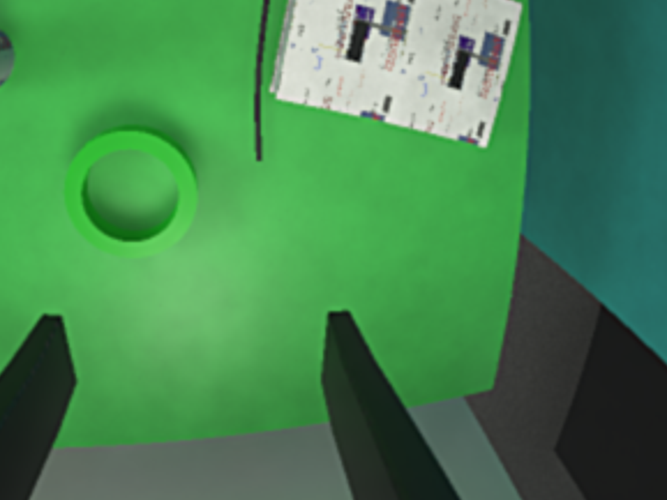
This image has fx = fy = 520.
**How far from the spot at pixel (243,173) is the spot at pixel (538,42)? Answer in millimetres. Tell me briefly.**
Looks like 647 millimetres.

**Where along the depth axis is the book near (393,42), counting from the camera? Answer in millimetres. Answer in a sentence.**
I'd estimate 352 millimetres.

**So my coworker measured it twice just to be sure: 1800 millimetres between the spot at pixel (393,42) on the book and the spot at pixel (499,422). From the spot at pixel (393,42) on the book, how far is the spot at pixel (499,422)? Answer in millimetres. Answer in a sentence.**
I get 1800 millimetres.

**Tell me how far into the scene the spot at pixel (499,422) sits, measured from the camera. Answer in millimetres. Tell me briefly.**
1854 millimetres.

